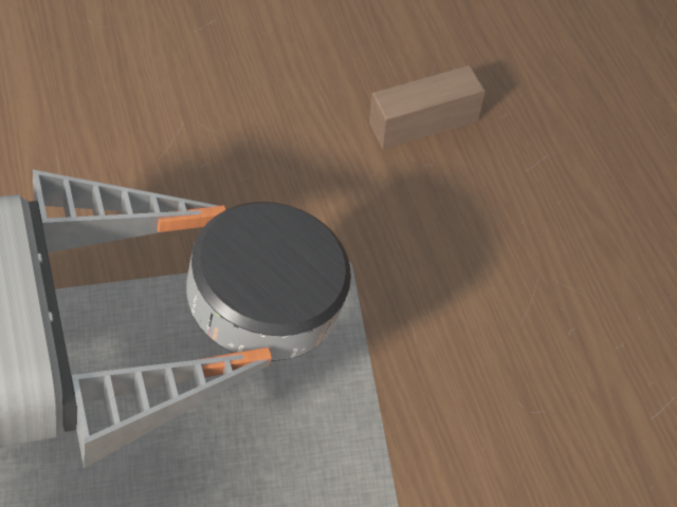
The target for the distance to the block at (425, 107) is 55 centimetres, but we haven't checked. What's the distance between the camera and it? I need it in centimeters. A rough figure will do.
roughly 68 centimetres
